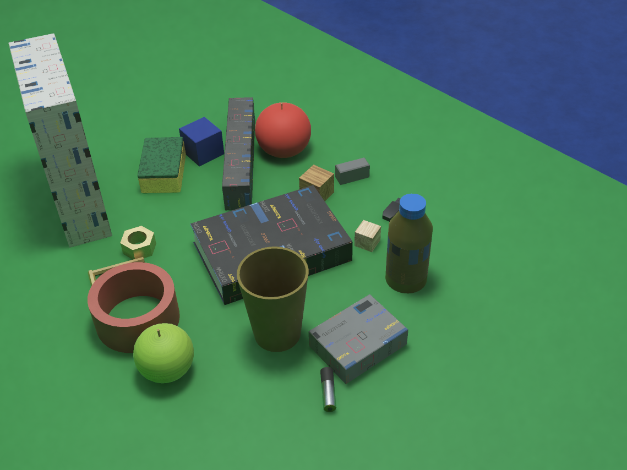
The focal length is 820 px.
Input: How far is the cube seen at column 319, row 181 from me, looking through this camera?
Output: 43in.
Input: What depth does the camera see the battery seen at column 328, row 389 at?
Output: 35in.
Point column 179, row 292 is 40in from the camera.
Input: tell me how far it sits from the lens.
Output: 40in.
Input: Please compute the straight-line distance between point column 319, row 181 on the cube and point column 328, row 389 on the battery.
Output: 13in.
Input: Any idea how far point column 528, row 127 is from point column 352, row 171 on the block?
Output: 56in.
